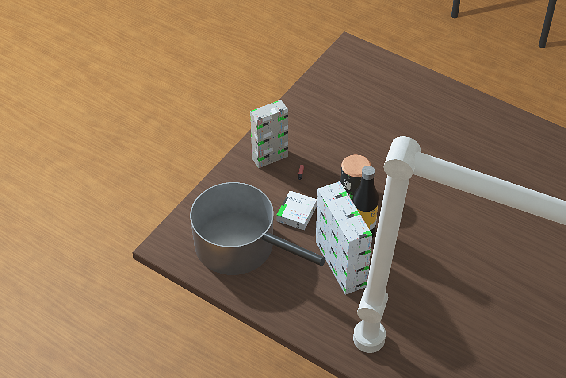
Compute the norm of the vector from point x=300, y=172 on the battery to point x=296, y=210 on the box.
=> It comes to 0.14 m.
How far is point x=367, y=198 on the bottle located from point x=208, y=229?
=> They're about 0.42 m apart.
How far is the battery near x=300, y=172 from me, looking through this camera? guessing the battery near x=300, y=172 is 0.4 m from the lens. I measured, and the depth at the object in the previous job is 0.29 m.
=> The camera is 2.76 m from the battery near x=300, y=172.
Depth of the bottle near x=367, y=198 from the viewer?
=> Estimated at 2.51 m.
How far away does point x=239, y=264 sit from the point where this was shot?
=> Point x=239, y=264 sits about 2.53 m away.
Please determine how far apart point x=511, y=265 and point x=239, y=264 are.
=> ~0.66 m
